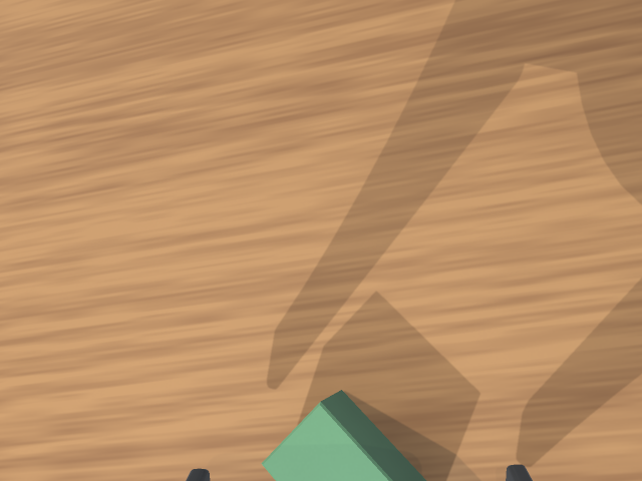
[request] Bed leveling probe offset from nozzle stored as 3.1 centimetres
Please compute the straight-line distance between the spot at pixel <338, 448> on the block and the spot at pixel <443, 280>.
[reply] 5.5 centimetres.
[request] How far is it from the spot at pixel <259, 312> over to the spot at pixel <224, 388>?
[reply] 2.6 centimetres.
